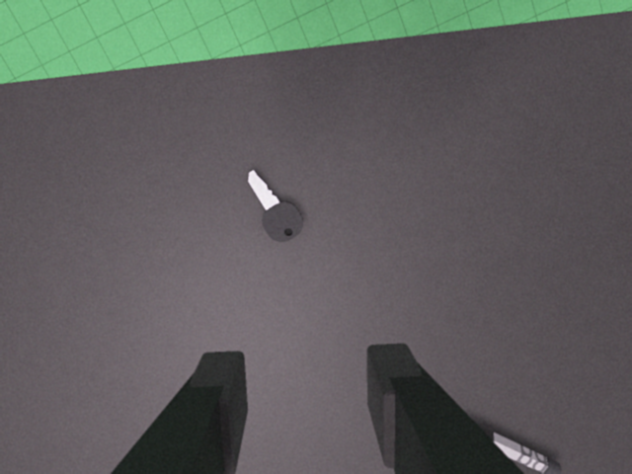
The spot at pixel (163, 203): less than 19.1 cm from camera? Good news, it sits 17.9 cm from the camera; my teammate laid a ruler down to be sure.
yes
